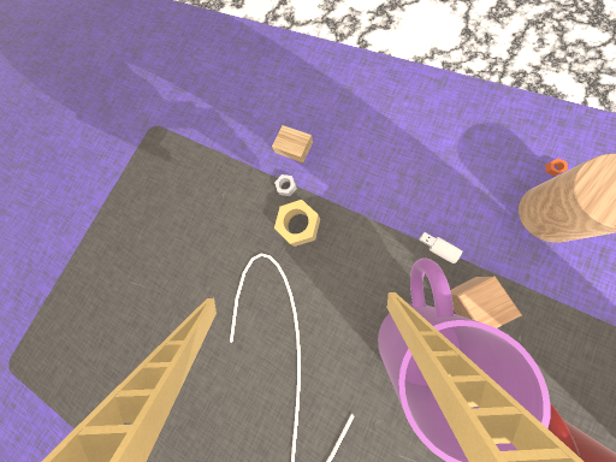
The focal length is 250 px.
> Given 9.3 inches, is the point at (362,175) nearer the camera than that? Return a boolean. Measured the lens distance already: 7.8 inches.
true
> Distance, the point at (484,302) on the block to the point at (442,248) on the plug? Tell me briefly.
Straight line: 1.6 inches.
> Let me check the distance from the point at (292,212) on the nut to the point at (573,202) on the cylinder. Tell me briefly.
Straight line: 6.4 inches.
